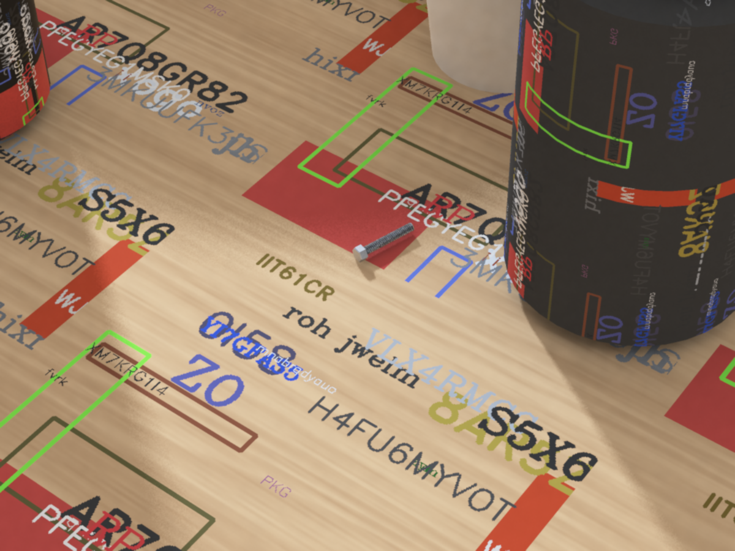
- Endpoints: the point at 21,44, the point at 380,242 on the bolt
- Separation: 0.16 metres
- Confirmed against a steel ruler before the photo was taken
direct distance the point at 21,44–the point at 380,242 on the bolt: 0.16 metres
